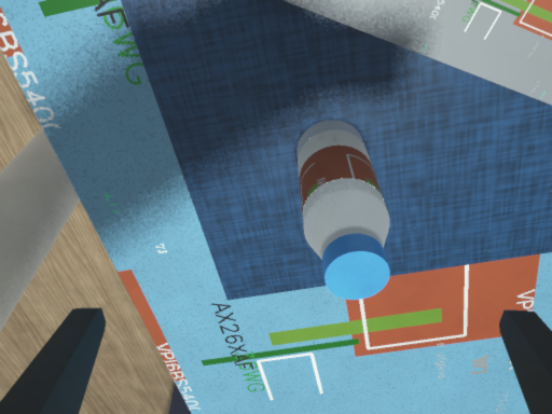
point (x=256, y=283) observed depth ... 39.2 centimetres
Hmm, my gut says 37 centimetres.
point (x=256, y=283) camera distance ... 39.2 centimetres
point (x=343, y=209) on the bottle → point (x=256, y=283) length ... 17.6 centimetres
